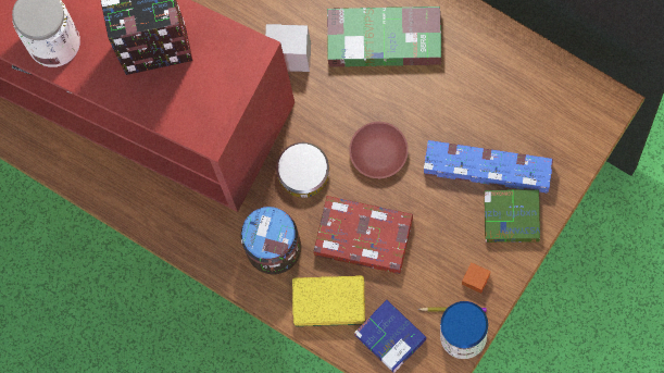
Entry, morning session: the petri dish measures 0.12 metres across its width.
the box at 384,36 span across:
0.09 metres
